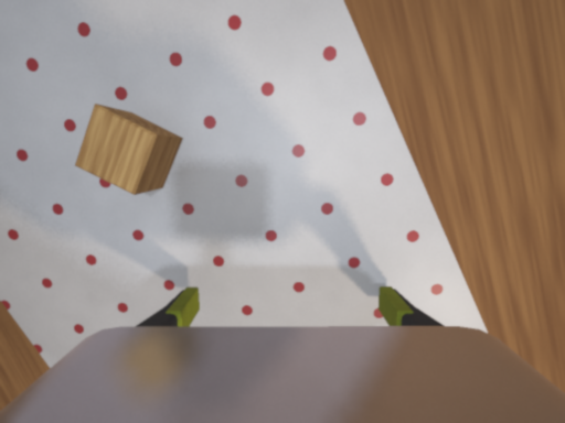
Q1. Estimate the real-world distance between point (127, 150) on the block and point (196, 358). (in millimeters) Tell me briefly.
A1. Measured point to point, point (127, 150) on the block and point (196, 358) are 94mm apart.

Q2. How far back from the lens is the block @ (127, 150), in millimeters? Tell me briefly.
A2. The distance between the lens and the block @ (127, 150) is 120mm.

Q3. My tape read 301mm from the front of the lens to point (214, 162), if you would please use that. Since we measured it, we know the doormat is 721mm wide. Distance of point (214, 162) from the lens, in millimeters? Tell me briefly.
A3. The camera is separated from point (214, 162) by 301mm.

